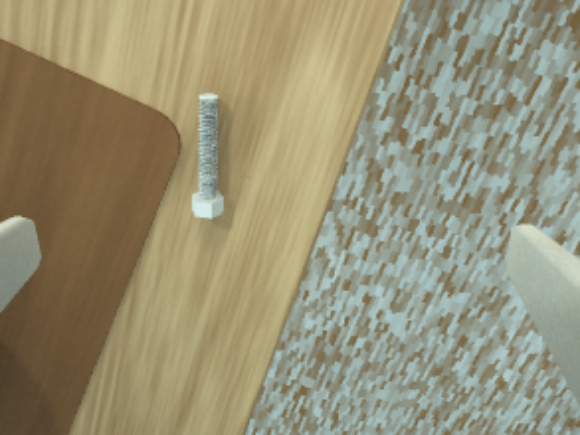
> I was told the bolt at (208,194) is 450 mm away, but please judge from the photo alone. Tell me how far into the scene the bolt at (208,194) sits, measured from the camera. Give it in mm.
Depth: 203mm.
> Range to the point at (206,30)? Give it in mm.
That's 176mm.
